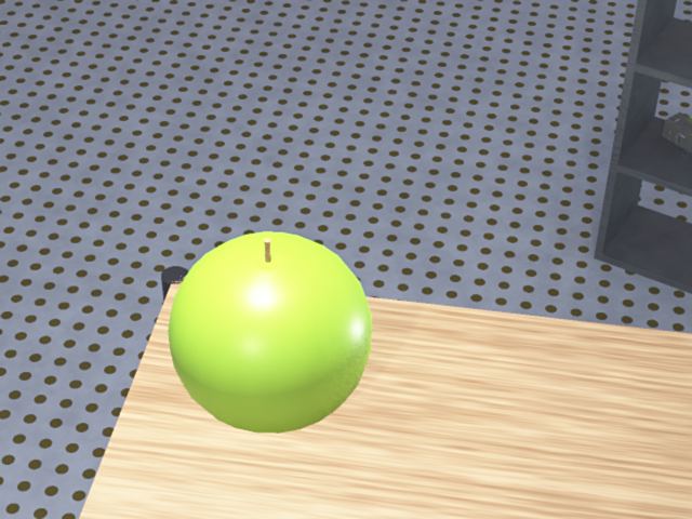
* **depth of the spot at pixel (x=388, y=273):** 2583 millimeters
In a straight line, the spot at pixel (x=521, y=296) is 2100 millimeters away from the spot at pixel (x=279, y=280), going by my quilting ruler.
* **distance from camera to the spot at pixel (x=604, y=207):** 2576 millimeters
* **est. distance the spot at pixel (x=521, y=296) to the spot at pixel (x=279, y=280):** 2100 millimeters
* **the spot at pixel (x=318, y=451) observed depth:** 541 millimeters
